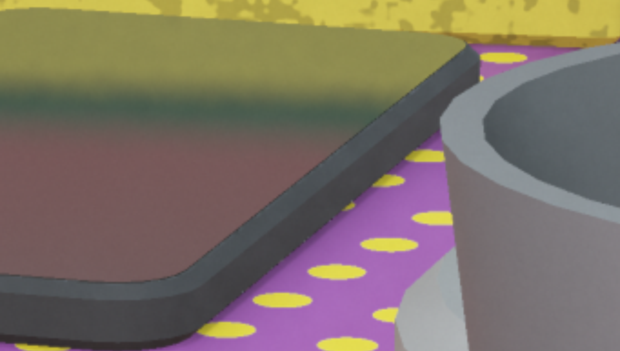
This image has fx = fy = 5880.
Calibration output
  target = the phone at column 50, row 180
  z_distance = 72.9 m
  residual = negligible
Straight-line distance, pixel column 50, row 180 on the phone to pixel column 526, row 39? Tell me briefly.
Estimated: 13.8 cm.
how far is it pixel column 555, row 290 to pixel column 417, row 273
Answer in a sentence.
It's about 32.7 cm.
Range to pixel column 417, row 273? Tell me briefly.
Roughly 71.9 cm.
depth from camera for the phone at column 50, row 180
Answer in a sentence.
That 72.9 m doesn't fit this picture. I'd estimate 72.9 cm.
